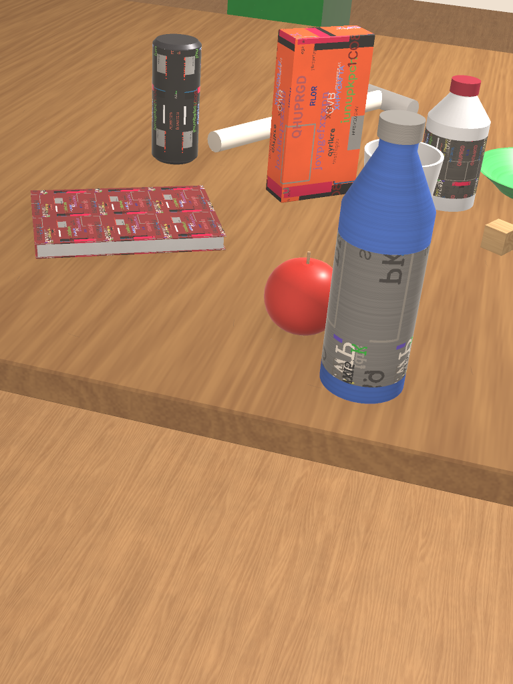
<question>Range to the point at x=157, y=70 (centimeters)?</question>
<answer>99.3 cm</answer>
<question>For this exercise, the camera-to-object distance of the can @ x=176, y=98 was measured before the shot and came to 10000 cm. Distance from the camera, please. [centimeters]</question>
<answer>Roughly 100.2 cm. The 10000 cm figure must have the wrong number or unit.</answer>
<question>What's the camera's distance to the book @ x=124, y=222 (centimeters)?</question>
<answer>87.8 cm</answer>
